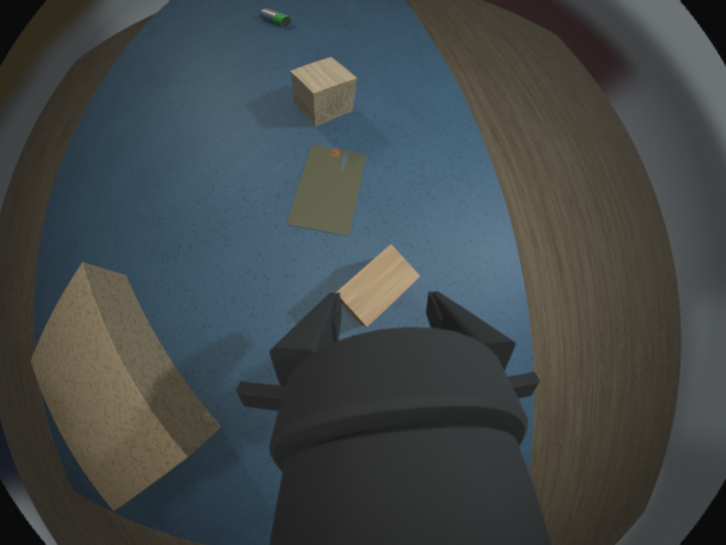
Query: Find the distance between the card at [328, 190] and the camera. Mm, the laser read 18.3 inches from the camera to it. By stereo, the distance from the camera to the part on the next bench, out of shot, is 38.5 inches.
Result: 18.3 inches
